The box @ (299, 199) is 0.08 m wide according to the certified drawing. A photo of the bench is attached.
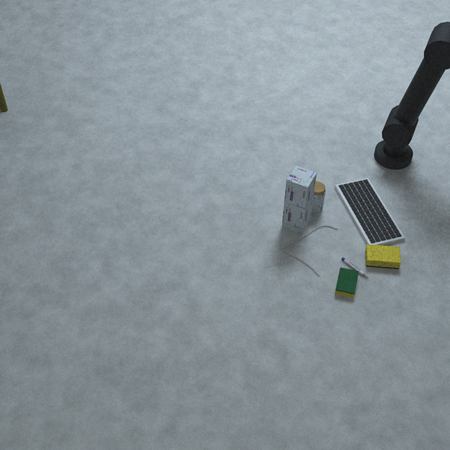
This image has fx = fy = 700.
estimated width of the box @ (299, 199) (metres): 0.08
